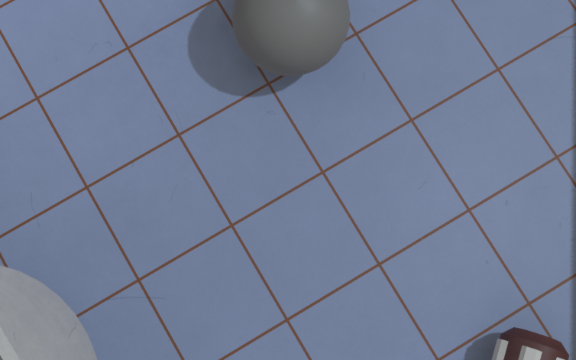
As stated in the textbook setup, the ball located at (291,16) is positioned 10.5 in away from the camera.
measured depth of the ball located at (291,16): 10.5 in
